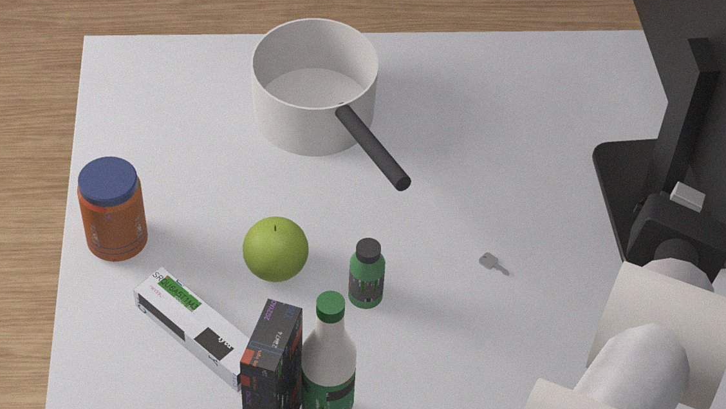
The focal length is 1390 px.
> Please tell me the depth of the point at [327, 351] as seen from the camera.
1.48 m
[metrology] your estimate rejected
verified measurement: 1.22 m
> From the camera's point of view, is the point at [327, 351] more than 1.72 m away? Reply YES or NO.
NO
